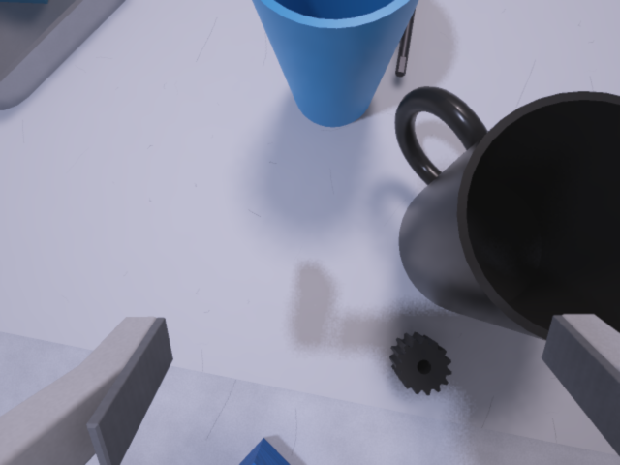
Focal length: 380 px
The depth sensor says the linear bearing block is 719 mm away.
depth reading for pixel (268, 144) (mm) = 235
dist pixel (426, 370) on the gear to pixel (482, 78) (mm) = 177
